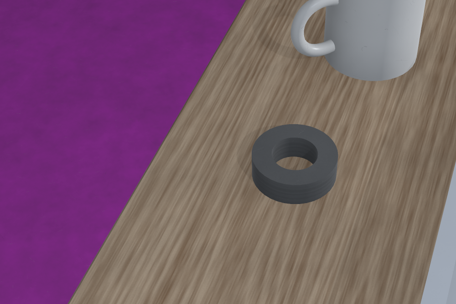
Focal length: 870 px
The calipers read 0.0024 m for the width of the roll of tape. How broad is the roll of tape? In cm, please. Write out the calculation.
0.0024 m can't be right, so I'll go by the picture.
Depth: about 59.4 cm
Edge pixels: (251, 164), (337, 164)
Size in pixels = 337 - 251 = 86 px
Actual size = depth * size in pixels / focal length = 59.4 * 86 / 870 = 5.9 cm
